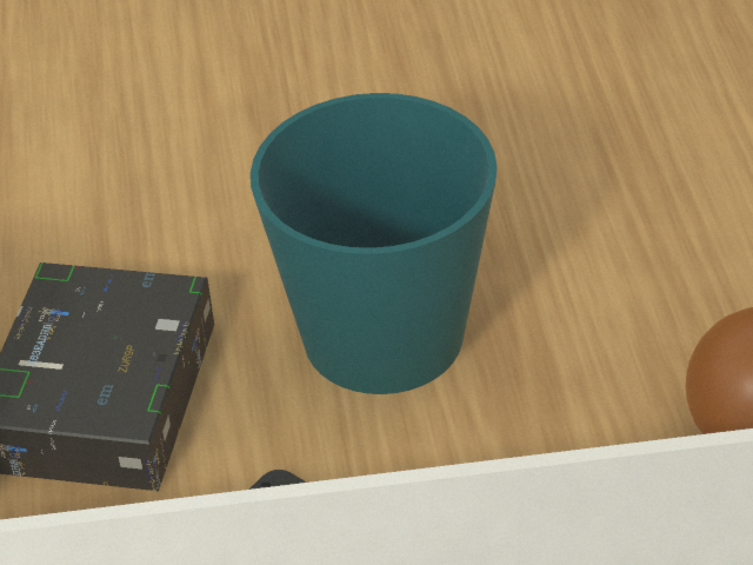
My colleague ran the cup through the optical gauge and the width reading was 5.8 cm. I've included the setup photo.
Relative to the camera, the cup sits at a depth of 53.8 cm.
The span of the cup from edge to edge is 5.8 cm.
